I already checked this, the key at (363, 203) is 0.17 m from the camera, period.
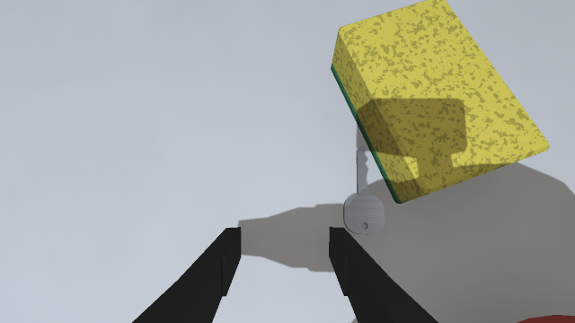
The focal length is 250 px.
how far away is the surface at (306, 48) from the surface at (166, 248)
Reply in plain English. I get 0.19 m.
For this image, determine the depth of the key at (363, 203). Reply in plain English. Using the given value, 0.17 m.
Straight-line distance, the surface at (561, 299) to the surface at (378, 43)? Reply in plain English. Straight line: 0.194 m.
